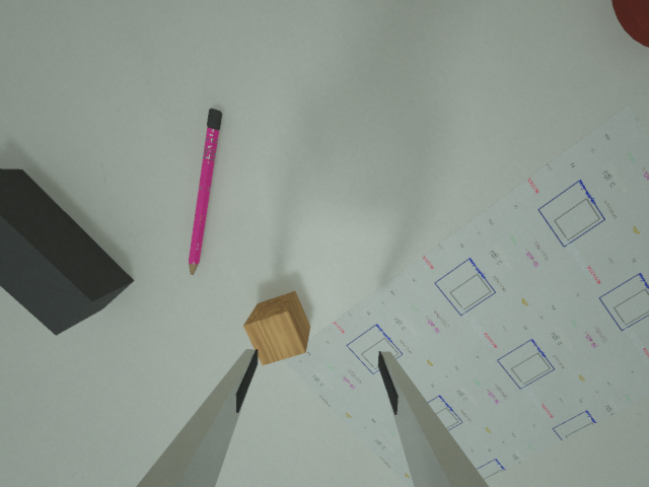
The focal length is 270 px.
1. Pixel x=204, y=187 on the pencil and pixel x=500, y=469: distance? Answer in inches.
Roughly 13.6 inches in a straight line.
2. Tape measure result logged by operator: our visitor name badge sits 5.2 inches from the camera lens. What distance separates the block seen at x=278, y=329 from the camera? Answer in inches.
7.1 inches from the camera.
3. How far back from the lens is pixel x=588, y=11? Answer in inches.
It's 6.2 inches away.
